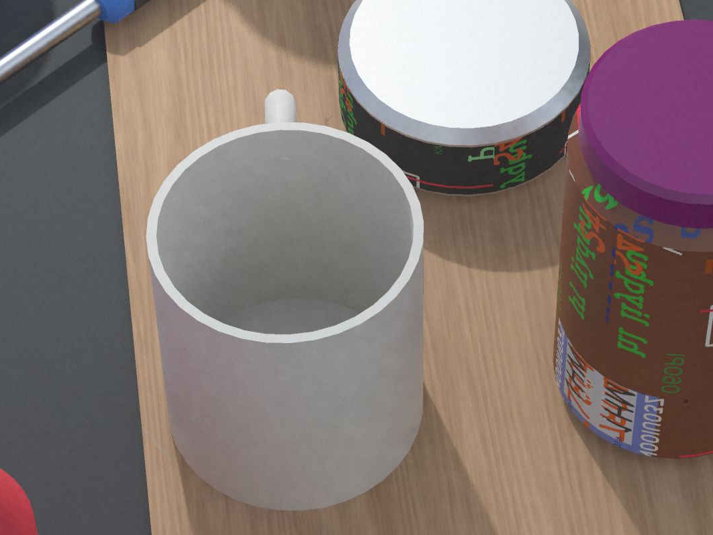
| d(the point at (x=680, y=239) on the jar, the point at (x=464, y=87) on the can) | 15.9 cm |
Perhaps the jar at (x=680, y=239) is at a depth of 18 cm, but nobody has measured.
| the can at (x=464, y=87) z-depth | 94.9 cm |
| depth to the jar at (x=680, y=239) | 80.9 cm |
